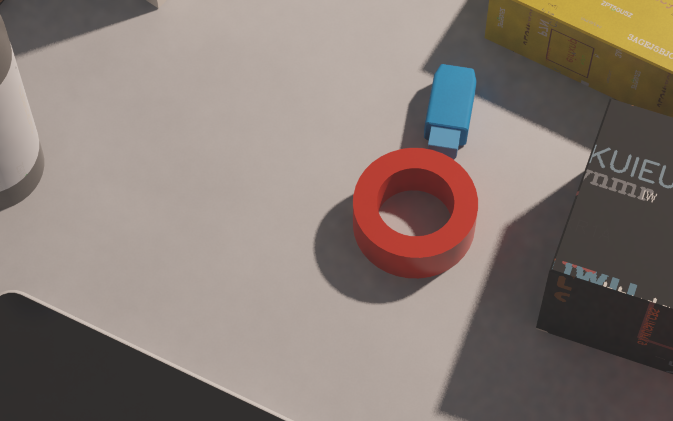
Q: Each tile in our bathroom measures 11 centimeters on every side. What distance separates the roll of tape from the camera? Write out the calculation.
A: Actual size: about 5.1 cm
Edge pixels: (353, 213), (477, 213)
Size in the image = 477 - 353 = 124 px
Focal length: about 1730 px
Depth = focal length * actual size / size in the image = 1730 * 5.1 / 124 = 71.2 cm
